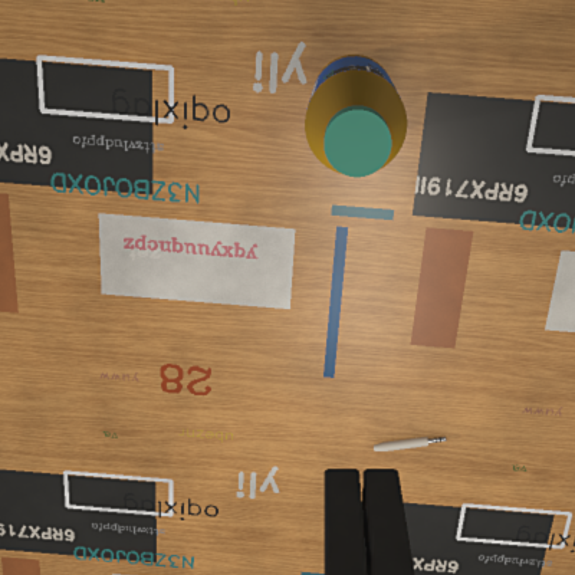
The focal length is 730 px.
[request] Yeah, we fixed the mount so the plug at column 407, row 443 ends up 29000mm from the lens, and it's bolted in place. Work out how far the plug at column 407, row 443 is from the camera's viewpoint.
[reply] Roughly 553mm. The 29000mm figure must have the wrong number or unit.
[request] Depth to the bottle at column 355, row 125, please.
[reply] Around 319mm.
